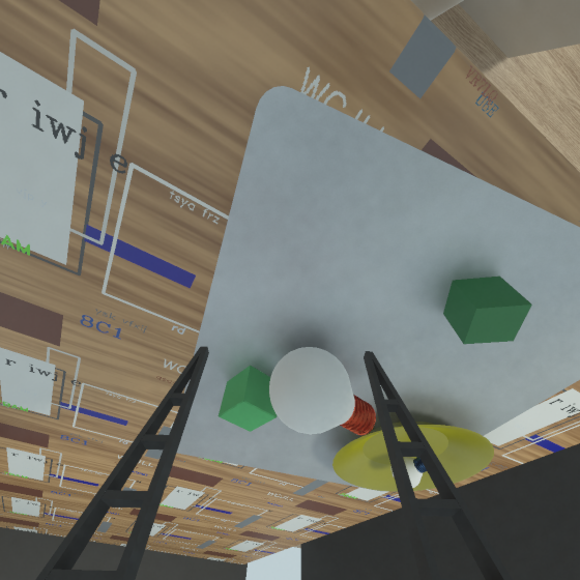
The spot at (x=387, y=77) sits 0.112 meters from the camera.
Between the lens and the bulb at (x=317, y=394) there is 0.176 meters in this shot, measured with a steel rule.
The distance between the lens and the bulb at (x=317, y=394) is 0.176 meters.
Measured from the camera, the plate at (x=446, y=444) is 0.309 meters away.
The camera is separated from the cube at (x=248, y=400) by 0.215 meters.
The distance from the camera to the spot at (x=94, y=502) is 0.087 meters.
